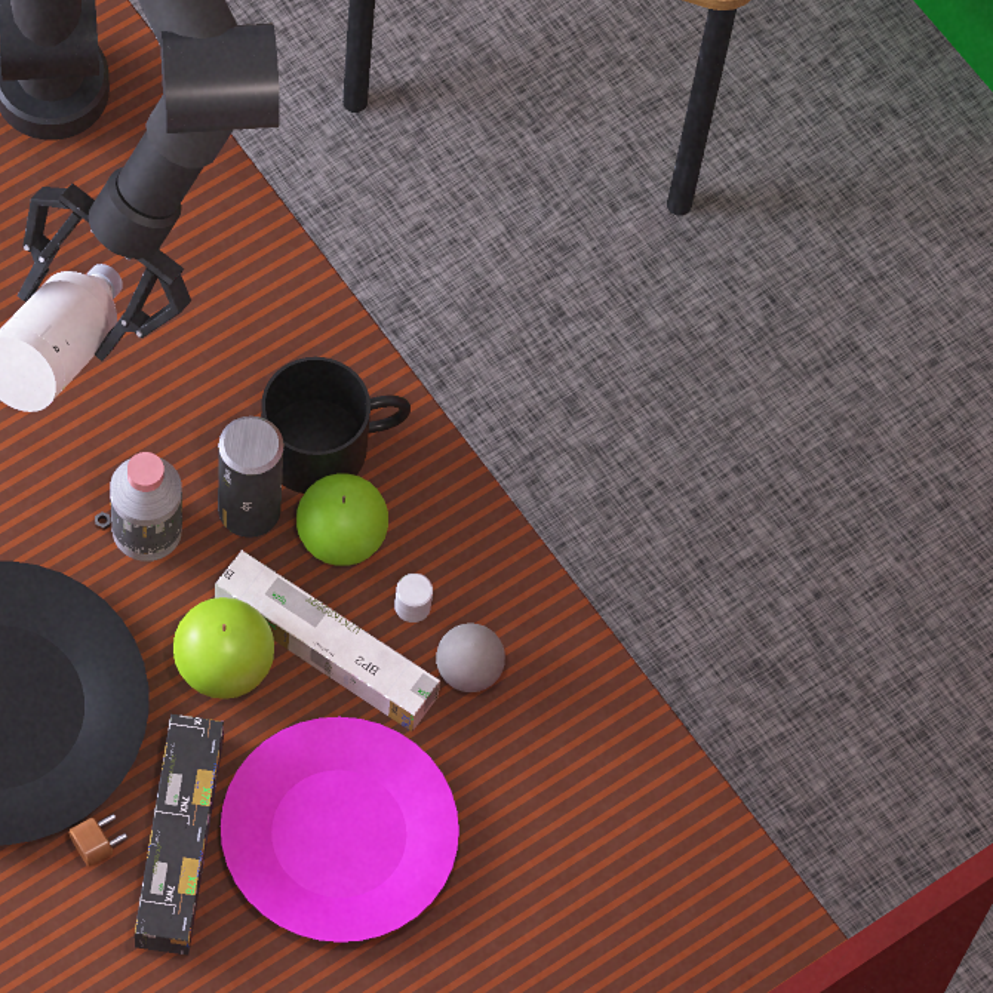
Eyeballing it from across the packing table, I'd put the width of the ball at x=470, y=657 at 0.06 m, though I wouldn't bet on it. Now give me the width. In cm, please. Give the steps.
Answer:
Depth ≈ 330.9 cm
Endpoints: (436, 658), (504, 658)
Size in pixels = 504 - 436 = 68 px
Focal length ≈ 4040 px
True size = depth · size in pixels / focal length = 330.9 · 68 / 4040 = 5.6 cm
